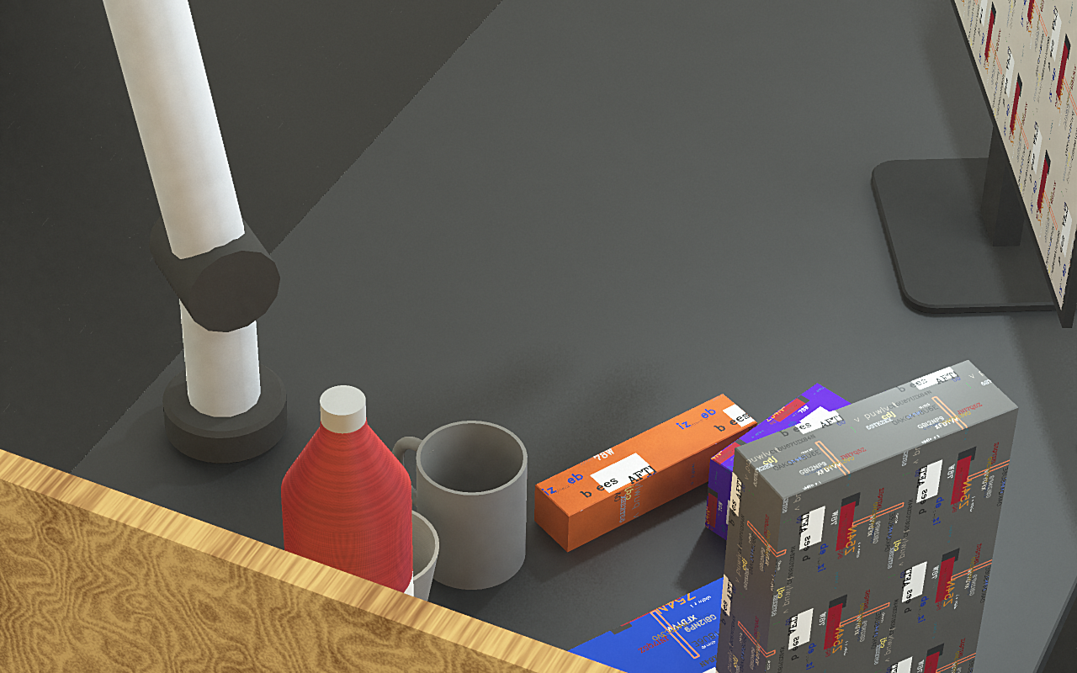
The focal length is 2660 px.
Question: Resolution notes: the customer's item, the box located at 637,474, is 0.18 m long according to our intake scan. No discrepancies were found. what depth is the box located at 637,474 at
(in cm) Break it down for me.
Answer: Real size ≈ 18.0 cm, as given
Edge pixels: (539, 524), (751, 418)
Size in the image = √((751 - 539)² + (524 - 418)²) = 237 px
Depth = focal length · real size / size in the image = 2660 · 18.0 / 237 = 202.0 cm
